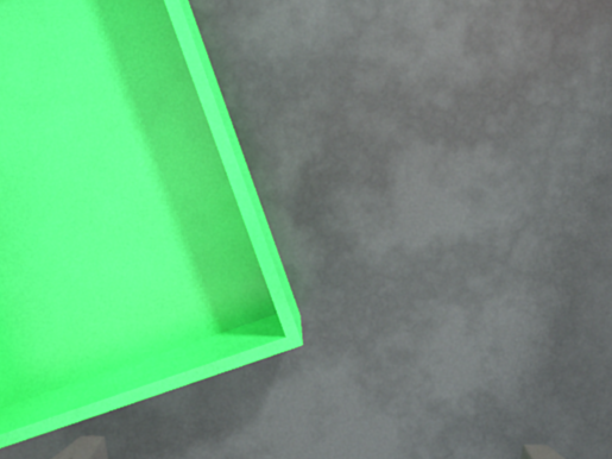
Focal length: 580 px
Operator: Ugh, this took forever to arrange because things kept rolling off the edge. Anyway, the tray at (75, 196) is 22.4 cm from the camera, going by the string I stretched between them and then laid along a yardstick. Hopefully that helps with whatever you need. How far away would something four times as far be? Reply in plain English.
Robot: It works out to 89.6 cm.
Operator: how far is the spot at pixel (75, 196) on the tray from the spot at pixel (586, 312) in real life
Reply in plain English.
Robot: I get 21.1 cm.
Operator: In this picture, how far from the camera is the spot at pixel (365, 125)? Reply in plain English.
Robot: 22.7 cm from the camera.
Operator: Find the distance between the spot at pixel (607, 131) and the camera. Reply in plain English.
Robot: The depth is 23.1 cm.
